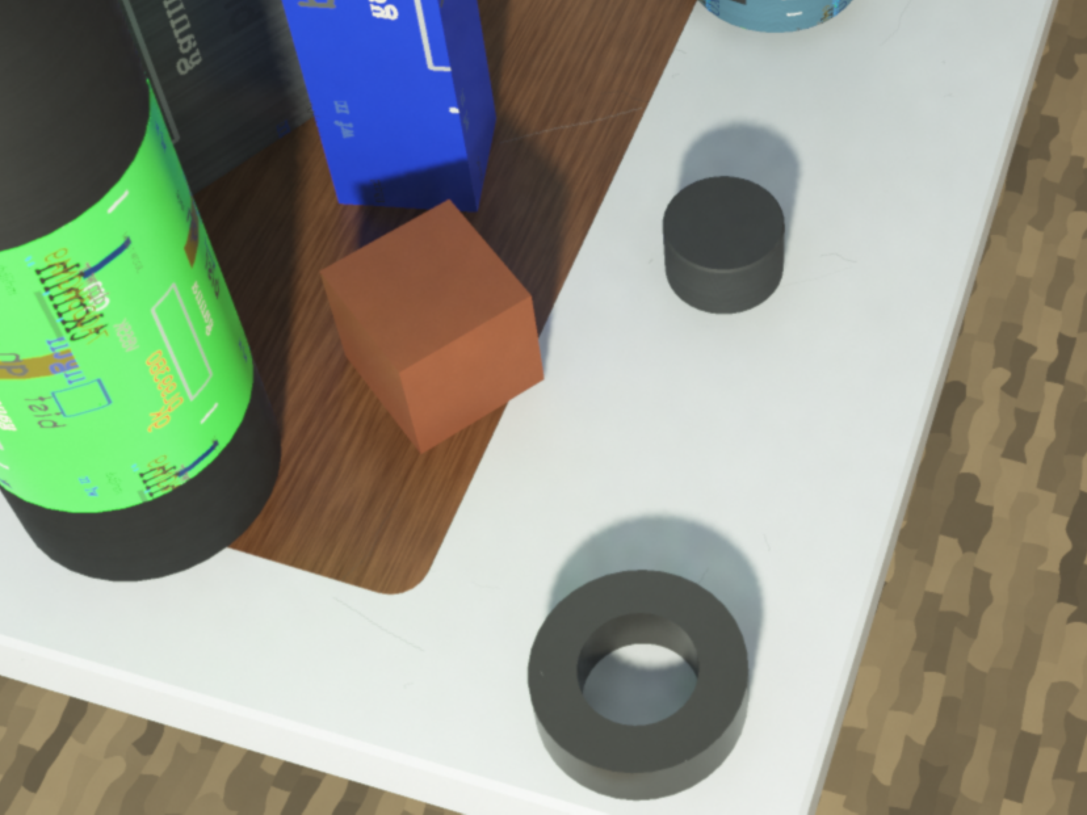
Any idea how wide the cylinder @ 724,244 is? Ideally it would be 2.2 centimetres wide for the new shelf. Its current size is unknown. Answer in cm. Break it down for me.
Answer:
Distance from the camera: about 58.5 cm
Edges: (663, 245), (784, 245)
Size in pixels = 784 - 663 = 121 px
Focal length: about 1960 px
Real size = distance from the camera * size in pixels / focal length = 58.5 * 121 / 1960 = 3.6 cm
